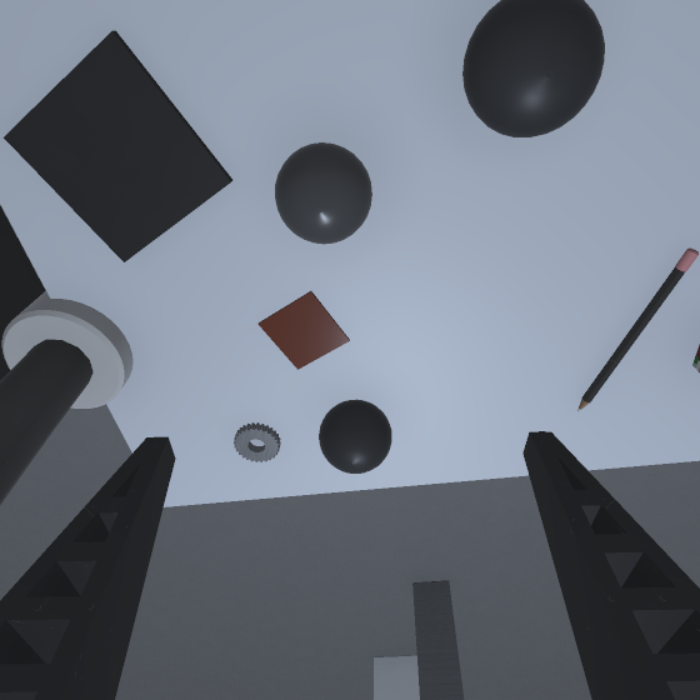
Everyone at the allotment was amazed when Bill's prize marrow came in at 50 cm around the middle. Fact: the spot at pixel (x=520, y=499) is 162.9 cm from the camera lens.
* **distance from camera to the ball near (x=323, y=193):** 28.3 cm
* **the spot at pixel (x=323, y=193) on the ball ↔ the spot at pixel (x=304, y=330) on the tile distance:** 13.1 cm
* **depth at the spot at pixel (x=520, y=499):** 162.9 cm
